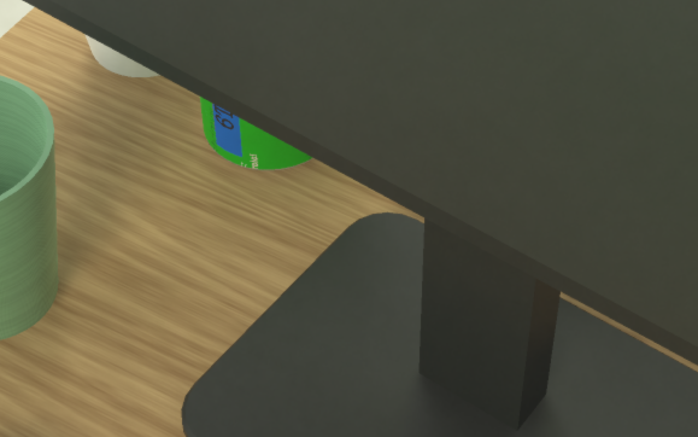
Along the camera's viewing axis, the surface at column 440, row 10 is 53.9 cm out.
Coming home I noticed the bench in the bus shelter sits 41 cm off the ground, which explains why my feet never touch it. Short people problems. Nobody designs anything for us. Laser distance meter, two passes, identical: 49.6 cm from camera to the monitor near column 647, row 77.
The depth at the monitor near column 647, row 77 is 49.6 cm.
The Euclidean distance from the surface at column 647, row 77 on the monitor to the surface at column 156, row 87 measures 42.8 cm.
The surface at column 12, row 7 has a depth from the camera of 223.9 cm.
